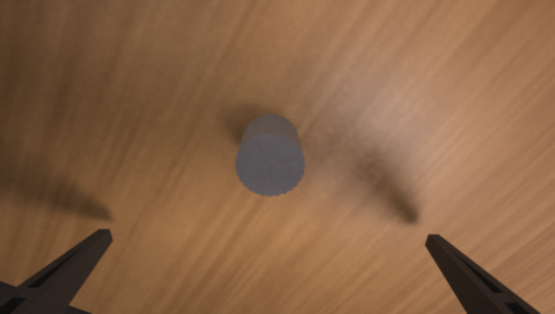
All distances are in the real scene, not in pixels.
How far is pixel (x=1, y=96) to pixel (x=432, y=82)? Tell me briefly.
About 12.6 centimetres, straight-line.

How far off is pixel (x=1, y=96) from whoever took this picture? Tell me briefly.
The depth is 7.6 centimetres.

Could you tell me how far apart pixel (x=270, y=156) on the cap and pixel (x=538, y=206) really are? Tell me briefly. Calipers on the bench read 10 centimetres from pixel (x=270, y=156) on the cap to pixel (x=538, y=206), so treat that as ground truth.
10 centimetres

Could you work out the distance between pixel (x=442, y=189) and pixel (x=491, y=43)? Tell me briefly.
It comes to 4.6 centimetres.

